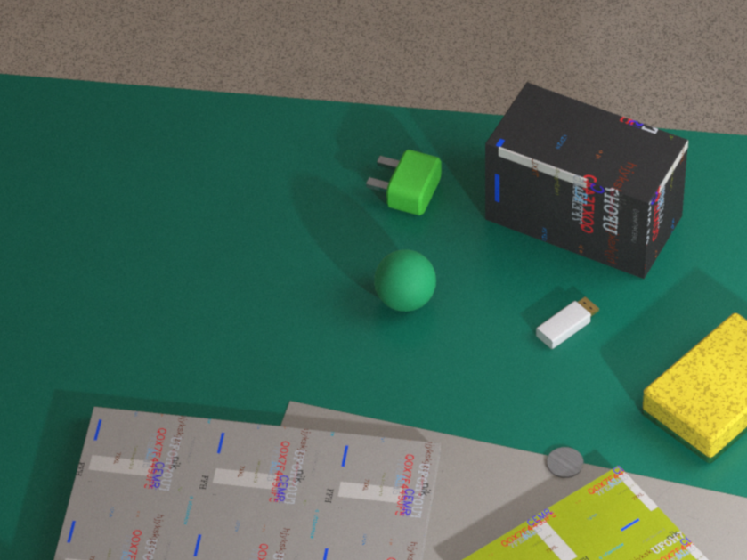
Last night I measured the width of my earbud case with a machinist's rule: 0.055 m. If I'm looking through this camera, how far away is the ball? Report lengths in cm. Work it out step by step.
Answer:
True size ≈ 4.2 cm
Edges: (374, 280), (435, 280)
Size in pixels = 435 − 374 = 61 px
Focal length ≈ 3080 px
Depth = focal length × true size / size in pixels = 3080 × 4.2 / 61 = 212.1 cm
